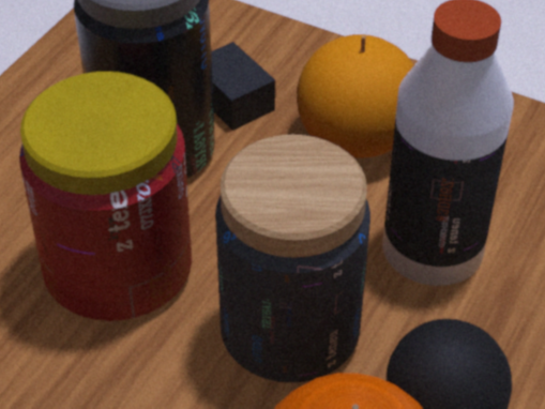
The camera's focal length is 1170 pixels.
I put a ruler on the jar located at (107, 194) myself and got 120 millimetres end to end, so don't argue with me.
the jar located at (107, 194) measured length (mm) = 120
